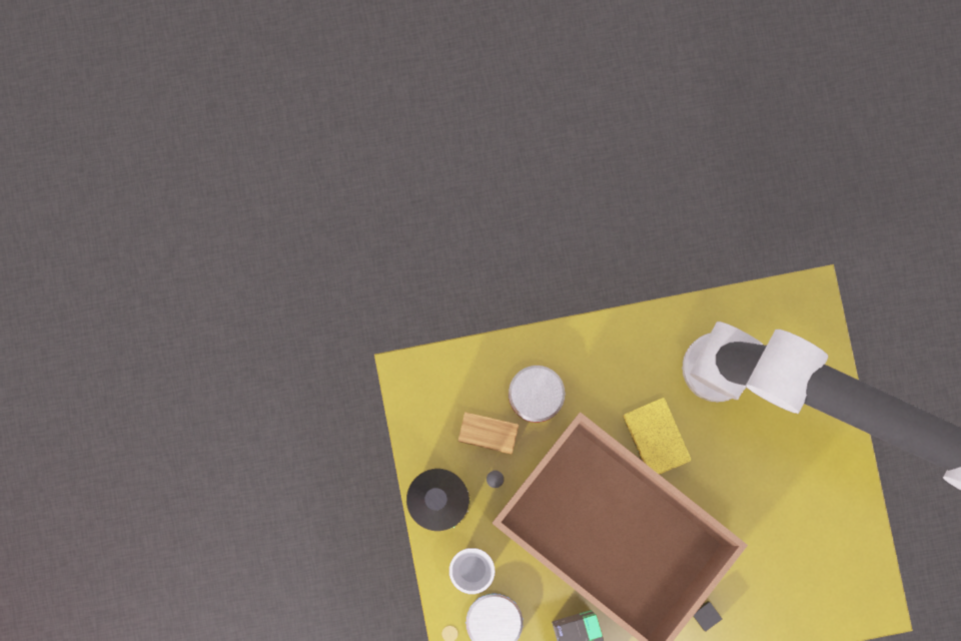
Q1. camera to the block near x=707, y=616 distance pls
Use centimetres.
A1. 292 cm

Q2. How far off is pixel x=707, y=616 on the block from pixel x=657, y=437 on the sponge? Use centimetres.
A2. 28 cm

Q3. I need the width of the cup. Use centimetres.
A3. 7 cm

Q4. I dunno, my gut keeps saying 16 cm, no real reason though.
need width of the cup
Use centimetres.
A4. 7 cm

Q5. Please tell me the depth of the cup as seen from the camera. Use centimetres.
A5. 295 cm

